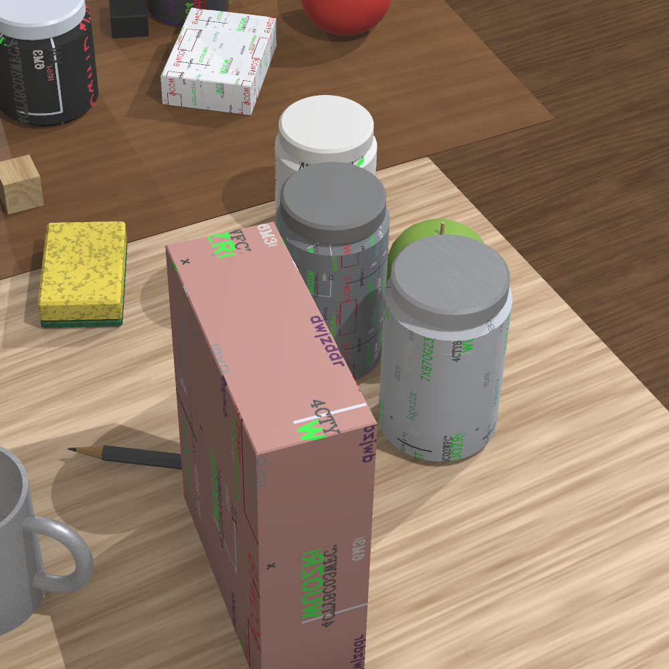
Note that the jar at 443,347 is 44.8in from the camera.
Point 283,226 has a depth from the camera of 47.3in.
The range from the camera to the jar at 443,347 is 44.8in.
